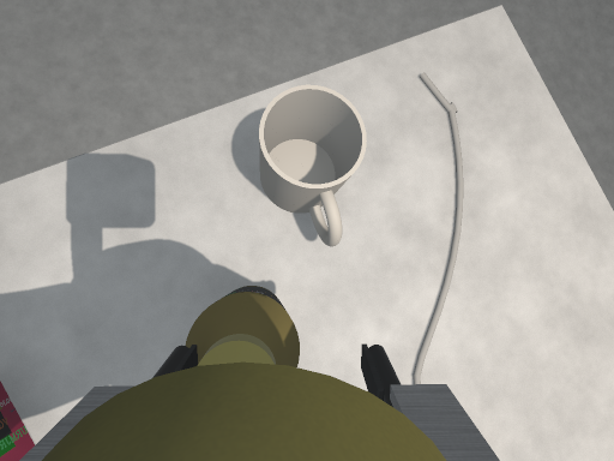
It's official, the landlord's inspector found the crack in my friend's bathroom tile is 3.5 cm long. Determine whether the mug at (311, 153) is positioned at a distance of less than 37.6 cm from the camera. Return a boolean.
True

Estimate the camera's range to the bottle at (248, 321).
14 cm

